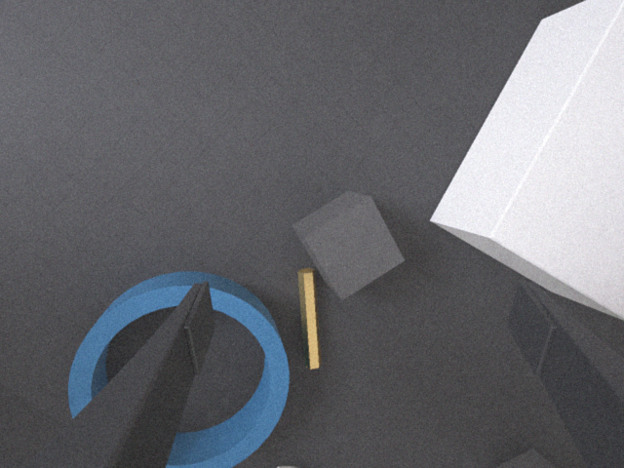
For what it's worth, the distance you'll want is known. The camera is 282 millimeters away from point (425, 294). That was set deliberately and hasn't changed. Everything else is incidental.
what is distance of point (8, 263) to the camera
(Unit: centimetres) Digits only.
22.7

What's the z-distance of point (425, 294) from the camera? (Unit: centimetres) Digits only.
28.2

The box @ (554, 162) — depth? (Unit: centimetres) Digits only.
21.2

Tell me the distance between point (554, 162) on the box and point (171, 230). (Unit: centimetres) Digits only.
20.6

